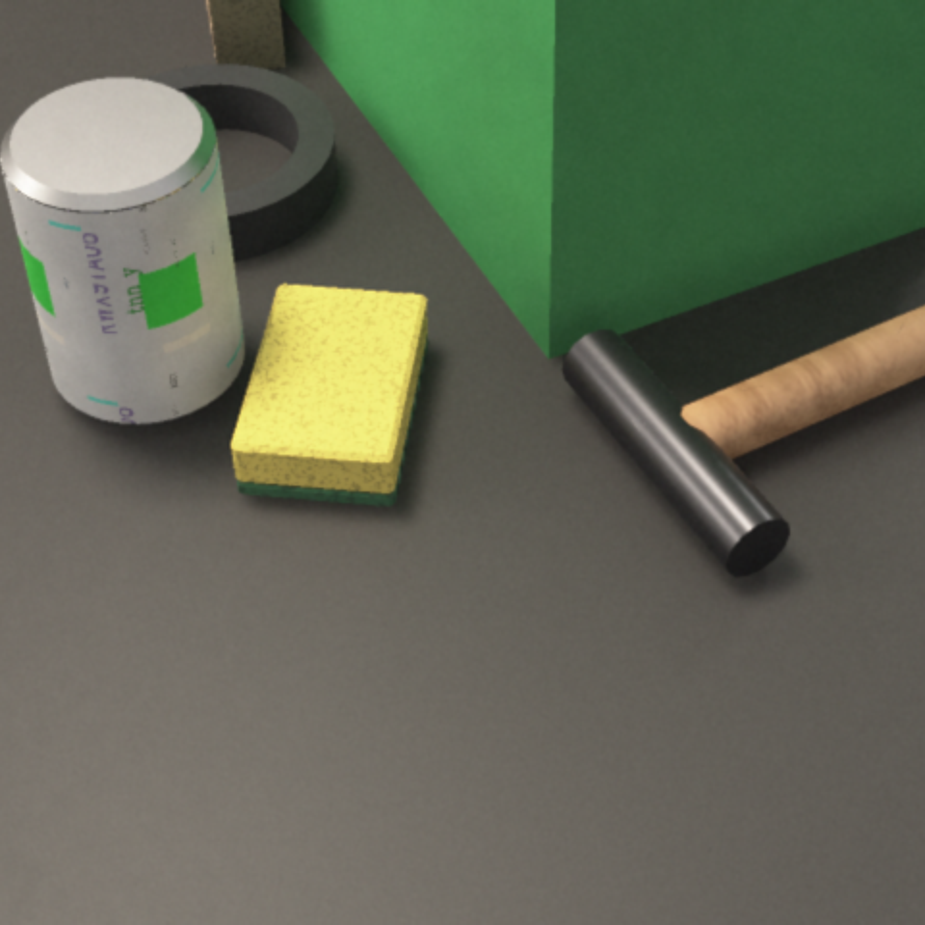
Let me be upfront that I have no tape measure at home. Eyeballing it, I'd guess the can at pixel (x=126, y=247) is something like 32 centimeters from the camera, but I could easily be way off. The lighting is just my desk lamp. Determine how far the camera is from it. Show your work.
Physical size ≈ 12.5 cm
Endpoints: (93, 81), (168, 420)
Size in pixels = √((168 − 93)² + (420 − 81)²) = 347 px
Focal length ≈ 1940 px
Distance = focal length × physical size ÷ size in pixels = 1940 × 12.5 ÷ 347 = 69.9 cm
